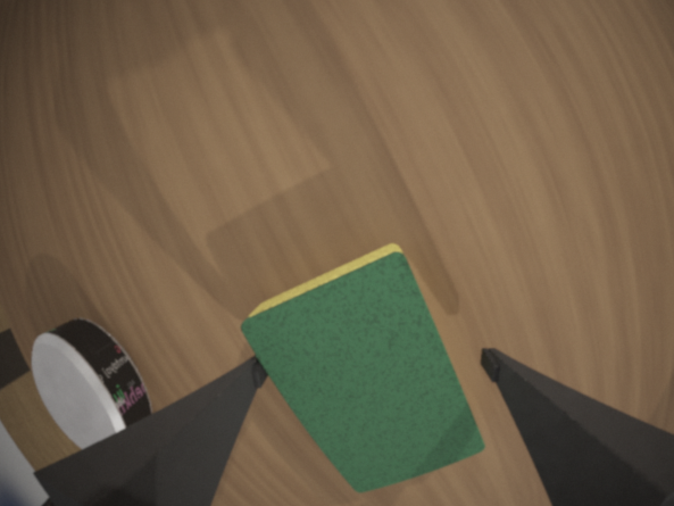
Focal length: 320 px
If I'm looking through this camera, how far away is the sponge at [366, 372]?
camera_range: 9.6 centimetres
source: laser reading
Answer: 9.6 centimetres
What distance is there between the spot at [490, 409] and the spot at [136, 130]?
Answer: Approx. 19.8 centimetres
